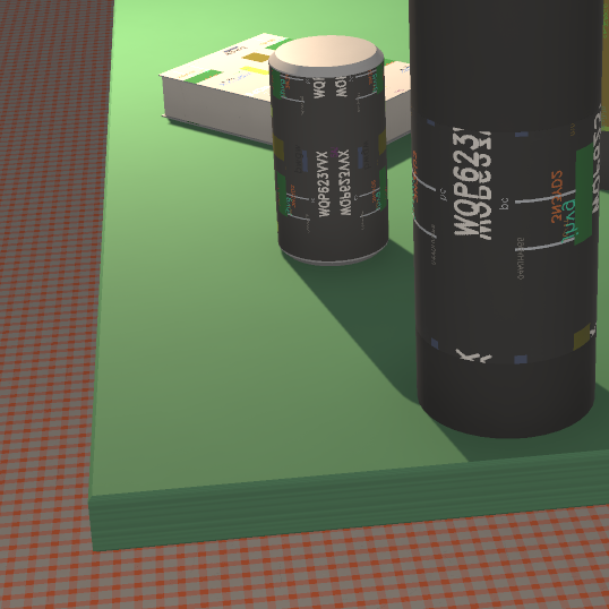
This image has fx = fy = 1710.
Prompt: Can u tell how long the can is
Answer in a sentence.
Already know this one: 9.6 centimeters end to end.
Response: The true length of the can, not its pixel size, is 9.6 centimeters.

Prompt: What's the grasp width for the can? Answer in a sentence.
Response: For the can, the width is 4.7 centimeters.

